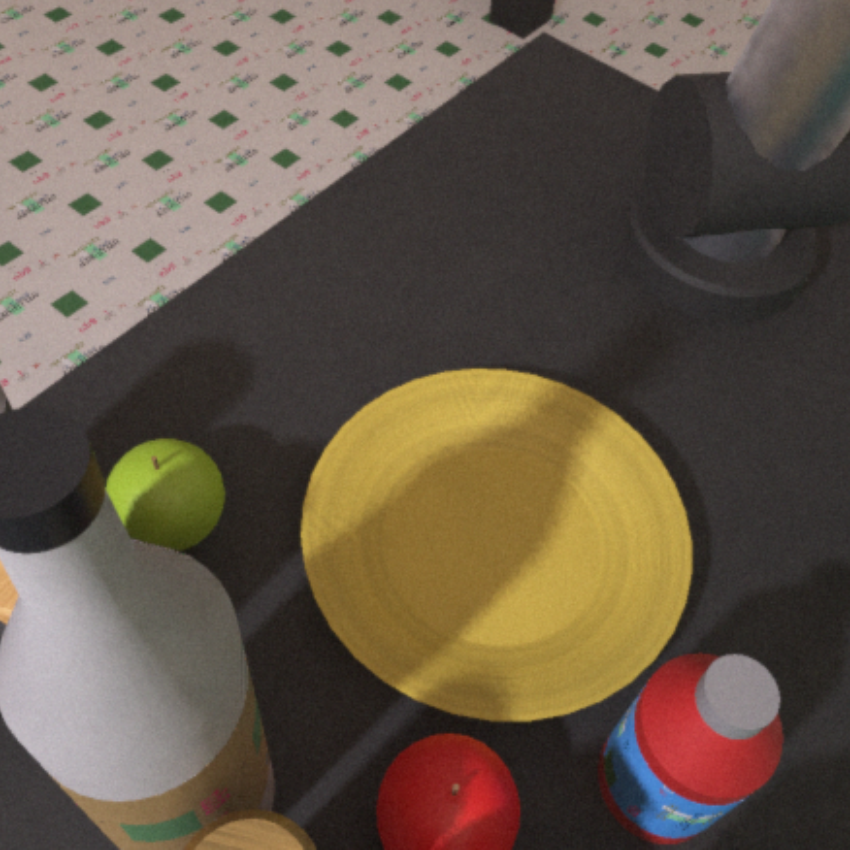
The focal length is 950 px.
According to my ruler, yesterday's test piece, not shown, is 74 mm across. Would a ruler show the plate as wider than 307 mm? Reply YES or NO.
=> NO
